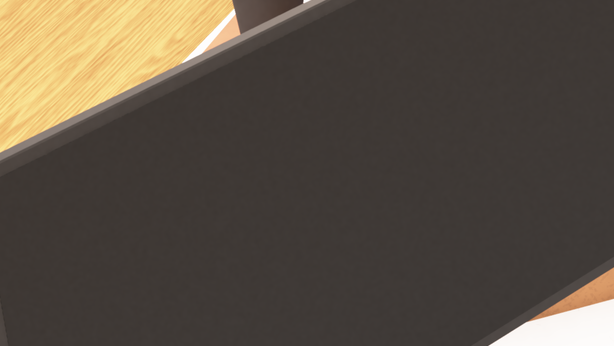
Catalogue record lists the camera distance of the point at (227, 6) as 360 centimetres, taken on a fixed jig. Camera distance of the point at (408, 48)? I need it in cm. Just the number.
143.2
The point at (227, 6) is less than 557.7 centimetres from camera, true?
Yes
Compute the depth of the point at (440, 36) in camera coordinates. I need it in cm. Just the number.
144.8
